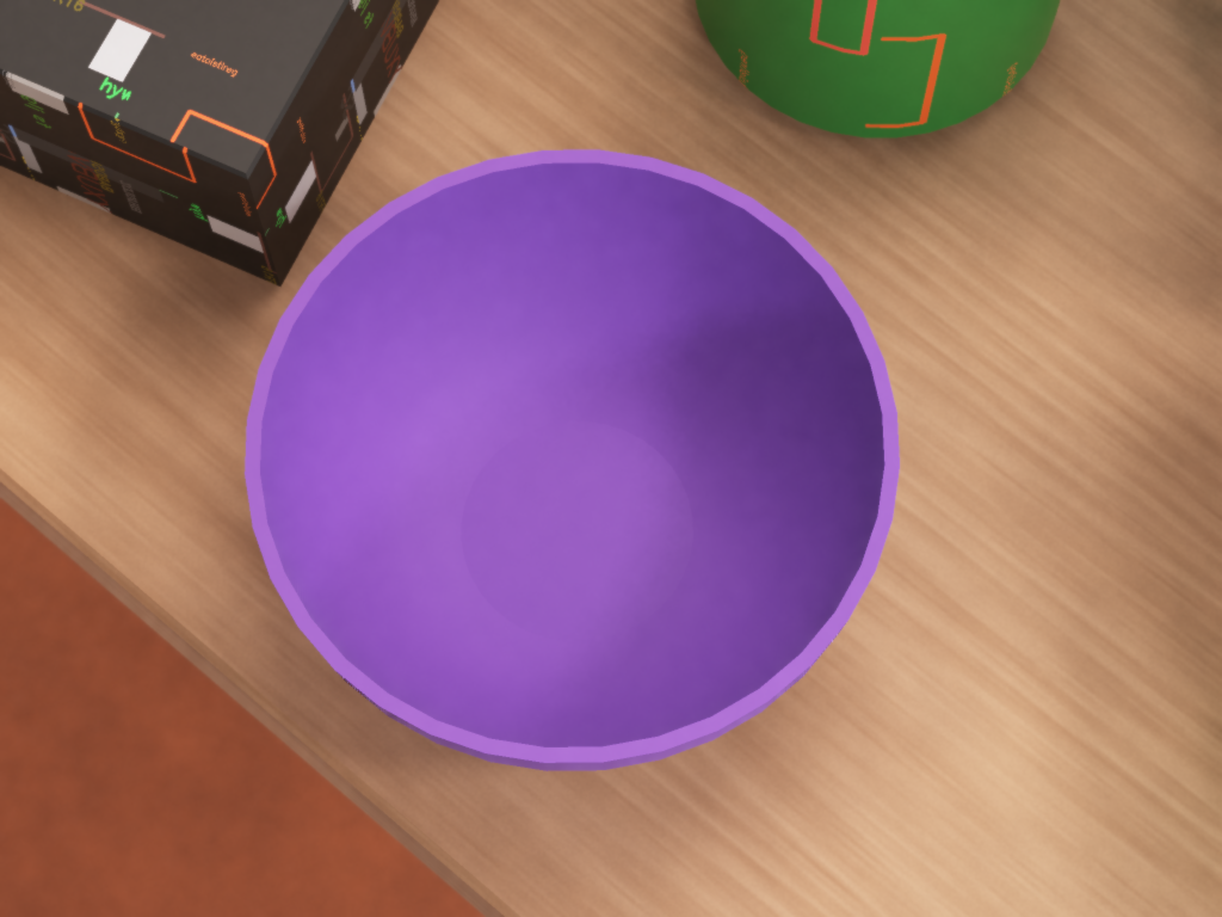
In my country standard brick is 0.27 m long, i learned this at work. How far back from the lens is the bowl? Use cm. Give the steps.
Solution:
True size ≈ 13.0 cm
Edges: (347, 683), (798, 232)
Size in the image = √((798 - 347)² + (683 - 232)²) = 638 px
Focal length ≈ 2630 px
Distance from the camera = focal length × true size / size in the image = 2630 × 13.0 / 638 = 53.6 cm
